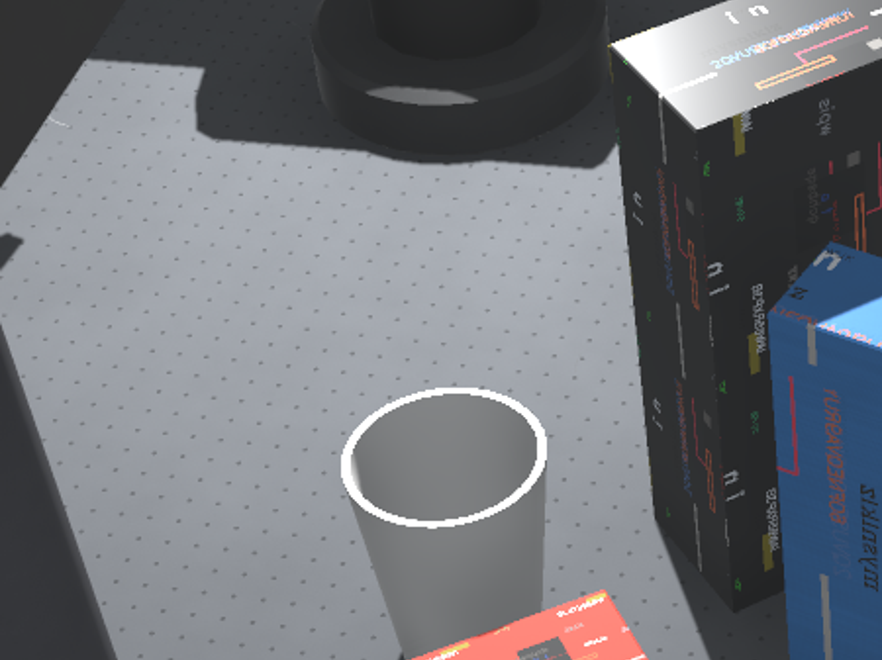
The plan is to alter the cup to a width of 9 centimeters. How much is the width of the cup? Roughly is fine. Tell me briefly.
The true width of the cup is 7 centimeters.
